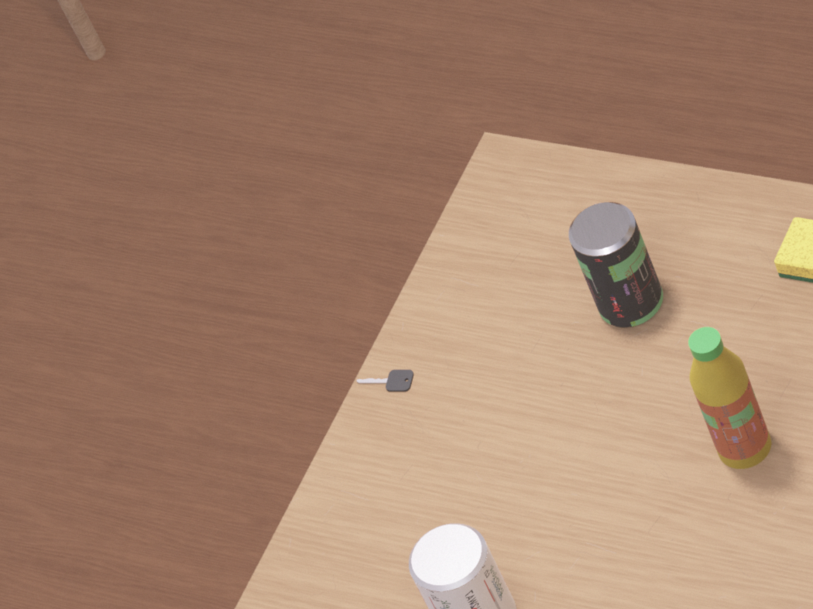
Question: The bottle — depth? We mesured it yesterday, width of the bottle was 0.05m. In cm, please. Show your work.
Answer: Actual size = 5.0 cm (from the question)
Endpoints: (700, 407), (752, 387)
Size in the image = √((752 − 700)² + (407 − 387)²) = 56 px
Focal length ≈ 3650 px
Depth = focal length × actual size ÷ size in the image = 3650 × 5.0 ÷ 56 = 325.9 cm
